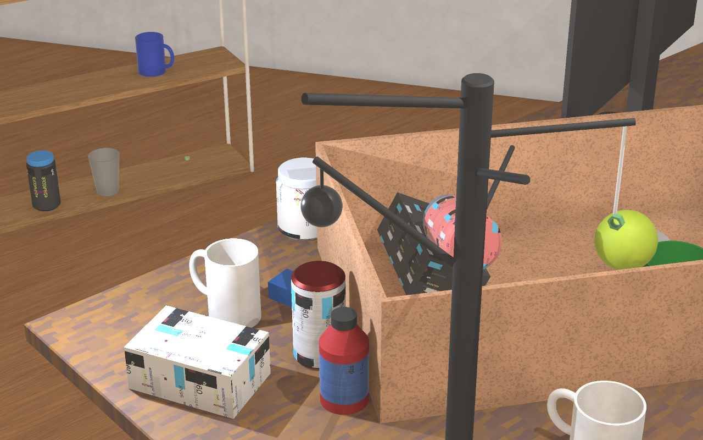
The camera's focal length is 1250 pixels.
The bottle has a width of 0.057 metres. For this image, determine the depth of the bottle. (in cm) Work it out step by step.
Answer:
Real span ≈ 5.7 cm, as given
Opposite edges: (319, 360), (368, 360)
Span in pixels = 368 - 319 = 49 px
Depth = focal length × real span / span in pixels = 1250 × 5.7 / 49 = 145.4 cm
